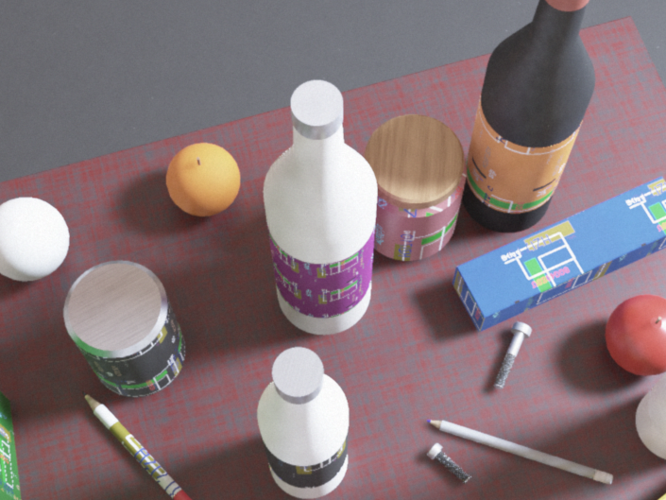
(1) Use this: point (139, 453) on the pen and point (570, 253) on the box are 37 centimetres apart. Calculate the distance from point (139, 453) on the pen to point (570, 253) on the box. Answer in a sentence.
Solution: The 3D distance between point (139, 453) on the pen and point (570, 253) on the box comes to 37 centimetres.
